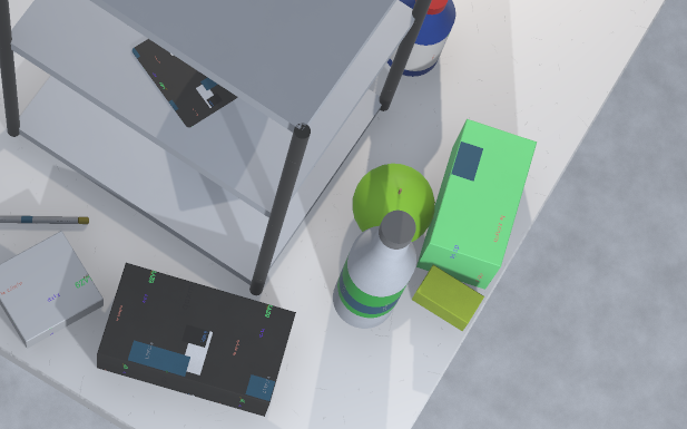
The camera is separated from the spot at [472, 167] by 1.93 m.
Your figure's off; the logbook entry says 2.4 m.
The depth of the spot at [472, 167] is 2.4 m.
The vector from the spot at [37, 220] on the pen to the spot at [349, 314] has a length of 0.38 m.
